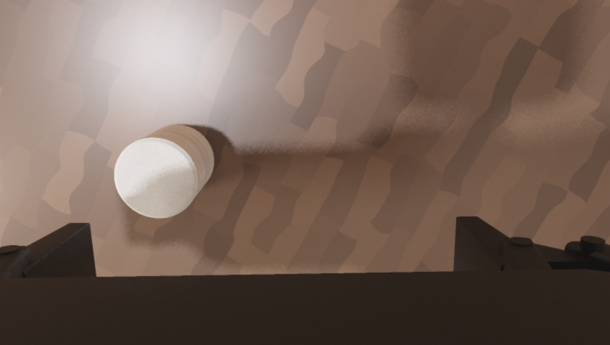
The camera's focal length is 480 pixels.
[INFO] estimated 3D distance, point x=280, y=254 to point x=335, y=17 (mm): 88
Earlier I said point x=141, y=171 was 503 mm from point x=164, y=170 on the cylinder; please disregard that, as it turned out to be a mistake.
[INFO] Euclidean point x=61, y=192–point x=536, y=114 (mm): 174
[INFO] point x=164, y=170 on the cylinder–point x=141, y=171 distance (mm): 7
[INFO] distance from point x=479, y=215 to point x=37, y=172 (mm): 164
